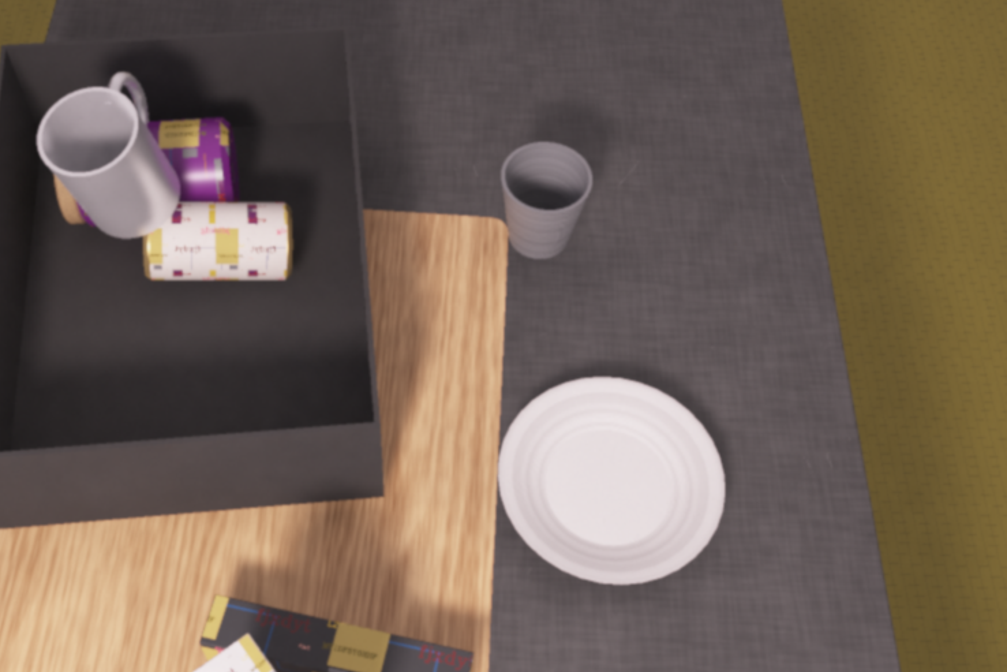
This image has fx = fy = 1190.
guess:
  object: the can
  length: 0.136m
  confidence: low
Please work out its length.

The true length of the can, not its pixel size, is 0.12m.

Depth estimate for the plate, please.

The plate is at a depth of 0.956m.

